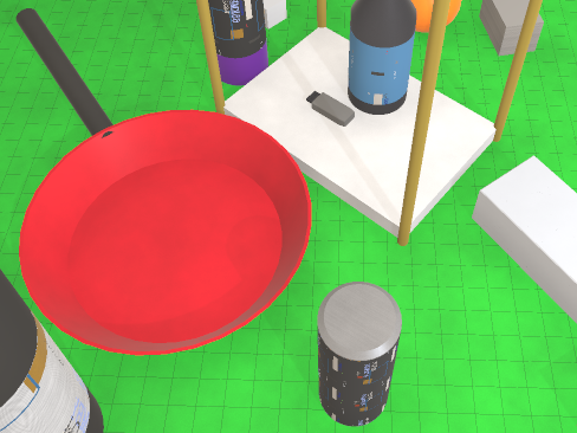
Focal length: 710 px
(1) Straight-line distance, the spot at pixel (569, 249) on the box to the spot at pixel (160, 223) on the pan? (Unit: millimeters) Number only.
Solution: 353
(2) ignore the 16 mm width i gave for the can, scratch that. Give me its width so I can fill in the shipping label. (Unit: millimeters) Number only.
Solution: 49
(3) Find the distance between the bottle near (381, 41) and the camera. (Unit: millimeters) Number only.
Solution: 622
